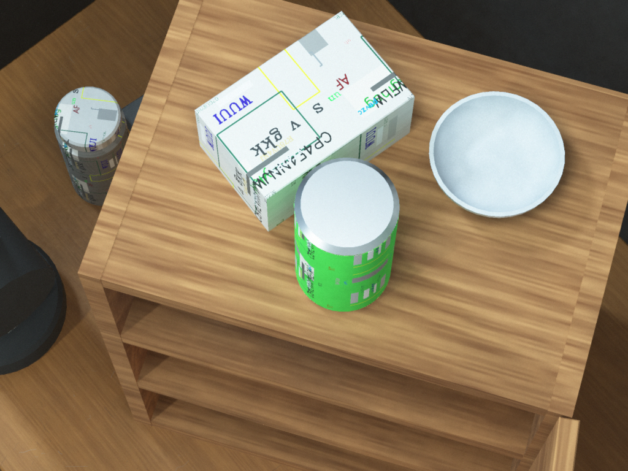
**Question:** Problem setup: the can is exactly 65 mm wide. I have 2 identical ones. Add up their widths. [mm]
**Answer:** 130 millimeters.

